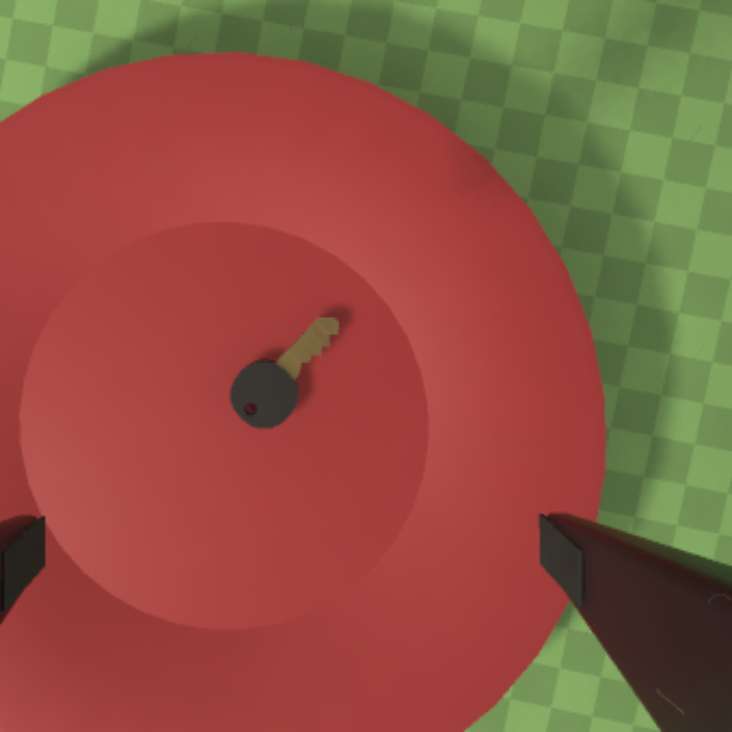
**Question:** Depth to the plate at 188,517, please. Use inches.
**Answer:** 8.2 inches.

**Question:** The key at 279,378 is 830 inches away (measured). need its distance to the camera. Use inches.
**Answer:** It looks closer to 7.9 inches, so I'd double-check that 830 inches.

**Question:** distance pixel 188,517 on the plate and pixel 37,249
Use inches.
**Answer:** 3.7 inches.

